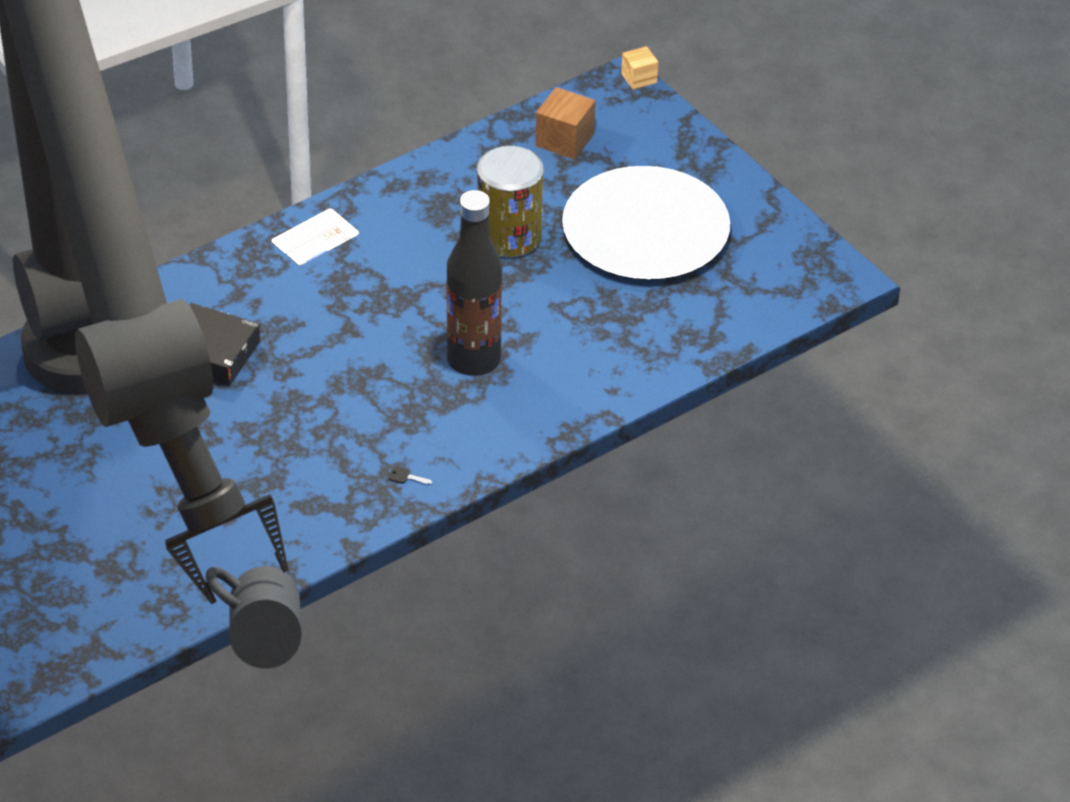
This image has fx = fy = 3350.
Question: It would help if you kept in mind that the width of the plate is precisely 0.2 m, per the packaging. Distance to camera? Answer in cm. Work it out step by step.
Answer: Actual size = 20.0 cm (as stated)
Edge pixels: (563, 222), (729, 222)
Apparent size = 729 - 563 = 166 px
Distance from the camera = focal length * actual size / apparent size = 3350 * 20.0 / 166 = 403.6 cm
